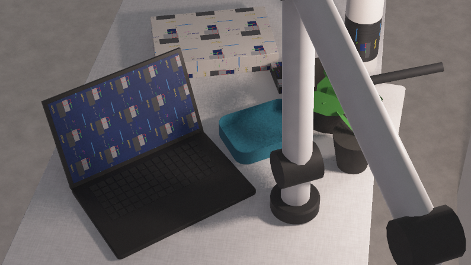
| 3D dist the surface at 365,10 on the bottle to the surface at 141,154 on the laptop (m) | 0.62 |
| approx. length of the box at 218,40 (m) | 0.3 |
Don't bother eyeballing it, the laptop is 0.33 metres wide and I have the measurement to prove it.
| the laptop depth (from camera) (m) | 1.98 |
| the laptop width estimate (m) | 0.33 |
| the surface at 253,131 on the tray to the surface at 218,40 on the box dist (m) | 0.3 |
